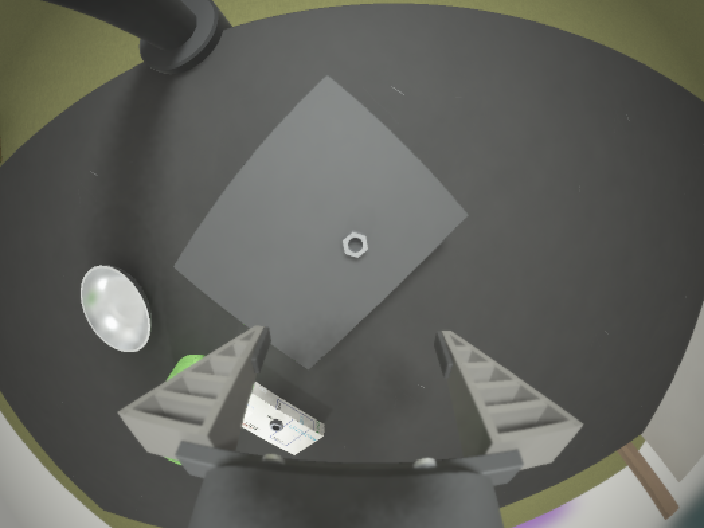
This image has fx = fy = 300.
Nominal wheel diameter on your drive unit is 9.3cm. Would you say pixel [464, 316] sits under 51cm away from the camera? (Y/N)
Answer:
Y.
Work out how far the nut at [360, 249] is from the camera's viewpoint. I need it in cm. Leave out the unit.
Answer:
21
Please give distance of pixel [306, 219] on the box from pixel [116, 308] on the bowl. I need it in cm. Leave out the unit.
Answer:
29
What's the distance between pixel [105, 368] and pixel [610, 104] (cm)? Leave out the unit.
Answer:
81
